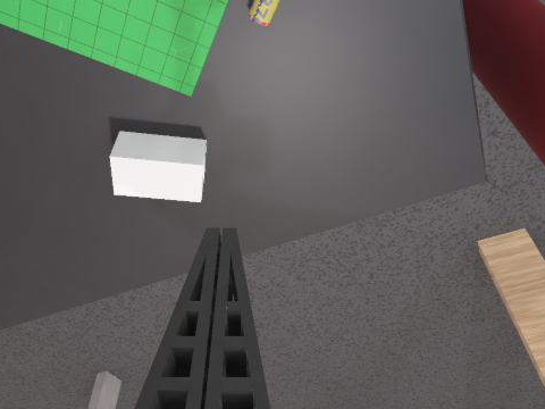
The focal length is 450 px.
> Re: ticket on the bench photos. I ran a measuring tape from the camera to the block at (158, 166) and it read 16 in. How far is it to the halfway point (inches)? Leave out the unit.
8
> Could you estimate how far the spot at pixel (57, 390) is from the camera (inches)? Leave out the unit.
102.9
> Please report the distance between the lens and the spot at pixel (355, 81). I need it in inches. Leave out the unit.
15.7
